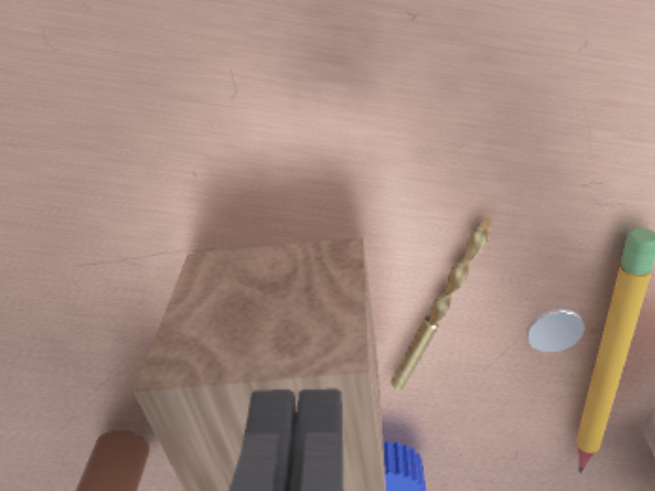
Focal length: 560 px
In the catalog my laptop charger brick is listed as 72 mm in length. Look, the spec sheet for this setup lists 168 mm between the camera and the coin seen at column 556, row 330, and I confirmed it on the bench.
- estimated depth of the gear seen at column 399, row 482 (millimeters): 196
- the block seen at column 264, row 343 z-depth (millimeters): 123
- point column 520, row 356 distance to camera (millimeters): 177
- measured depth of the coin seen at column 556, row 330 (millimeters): 168
